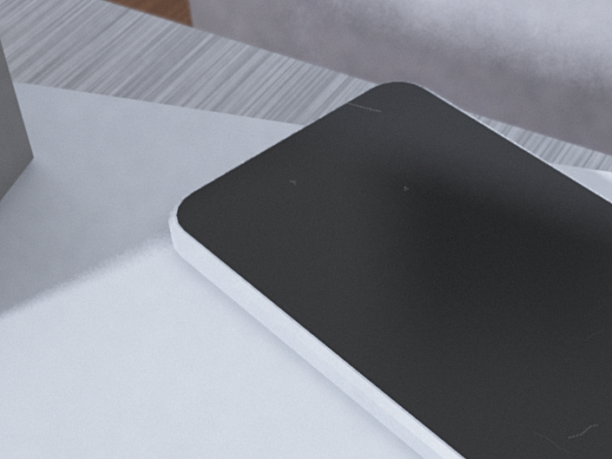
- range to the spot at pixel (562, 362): 26 centimetres
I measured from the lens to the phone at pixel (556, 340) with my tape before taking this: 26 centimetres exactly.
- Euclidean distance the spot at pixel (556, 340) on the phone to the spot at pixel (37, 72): 17 centimetres
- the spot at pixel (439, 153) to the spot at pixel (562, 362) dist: 7 centimetres
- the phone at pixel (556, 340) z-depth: 26 centimetres
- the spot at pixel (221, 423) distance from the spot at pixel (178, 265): 5 centimetres
